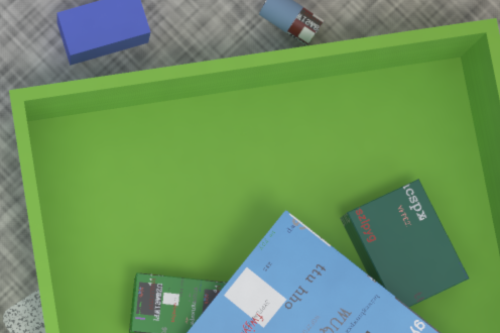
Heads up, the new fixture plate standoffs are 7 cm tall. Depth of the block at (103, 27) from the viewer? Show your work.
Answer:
Physical size ≈ 7.2 cm
Edge pixels: (62, 39), (144, 15)
Size in the image = √((144 − 62)² + (39 − 15)²) = 85 px
Focal length ≈ 1360 px
Depth = focal length × physical size ÷ size in the image = 1360 × 7.2 ÷ 85 = 115.2 cm
